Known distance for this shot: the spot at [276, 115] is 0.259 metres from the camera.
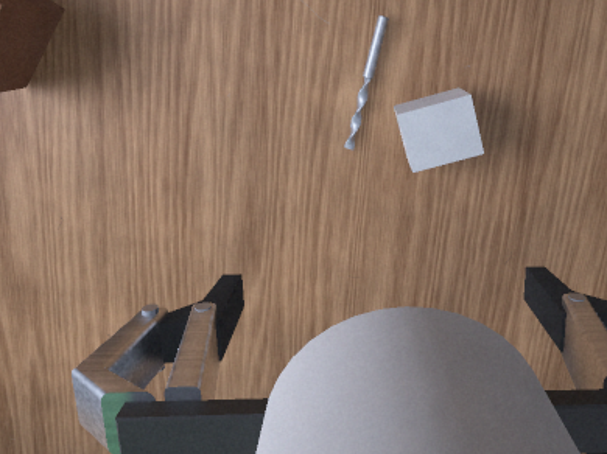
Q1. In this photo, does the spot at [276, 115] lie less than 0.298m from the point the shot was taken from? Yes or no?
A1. Yes.

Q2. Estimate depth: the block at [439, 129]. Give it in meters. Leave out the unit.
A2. 0.226

